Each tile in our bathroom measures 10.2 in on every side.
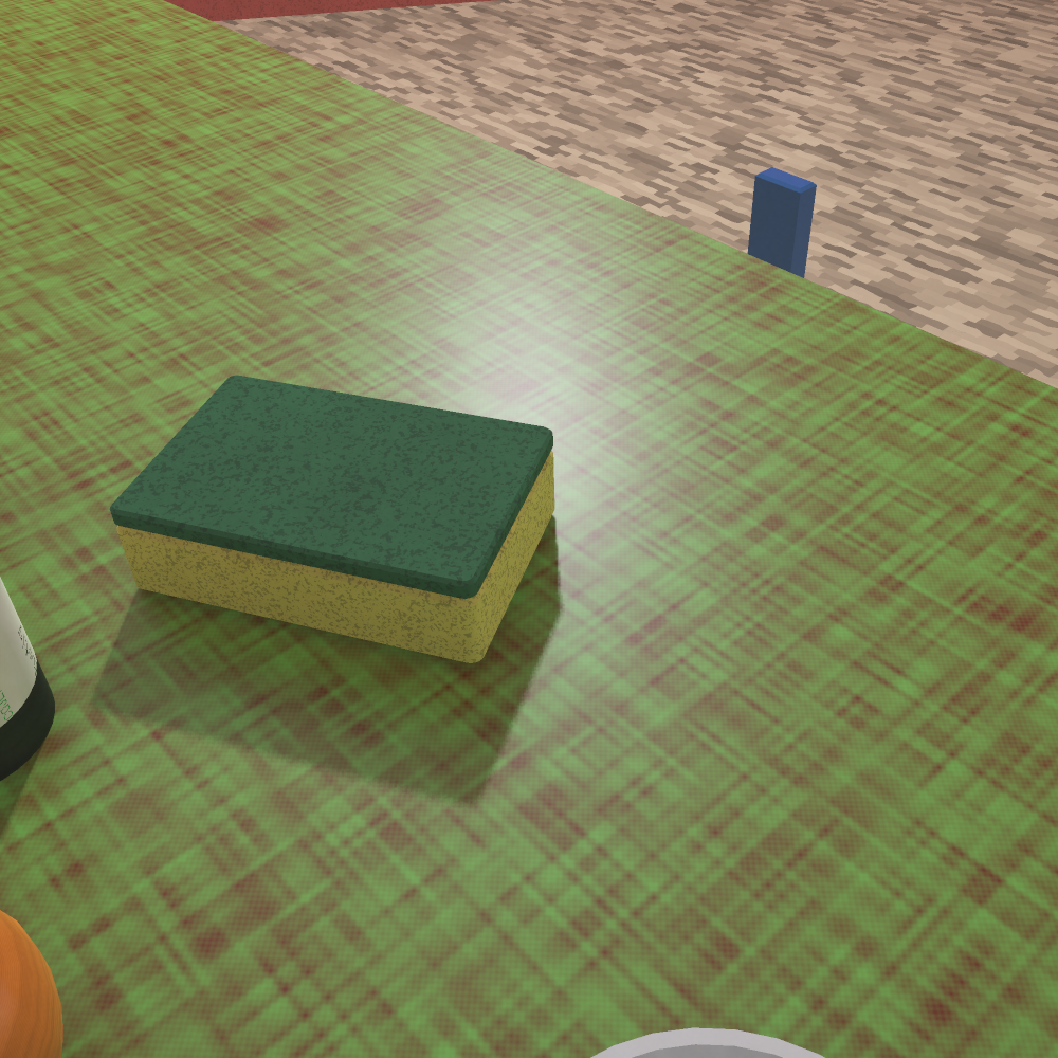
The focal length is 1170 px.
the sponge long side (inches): 4.3
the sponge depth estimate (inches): 11.9
